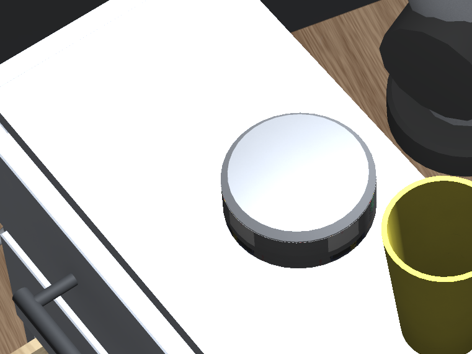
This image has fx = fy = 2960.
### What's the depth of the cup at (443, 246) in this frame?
It's roughly 1.58 m from the lens.

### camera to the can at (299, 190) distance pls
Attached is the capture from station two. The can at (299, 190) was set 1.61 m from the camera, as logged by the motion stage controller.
Based on your figure, 1.61 m.

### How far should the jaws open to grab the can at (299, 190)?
0.08 m wide.

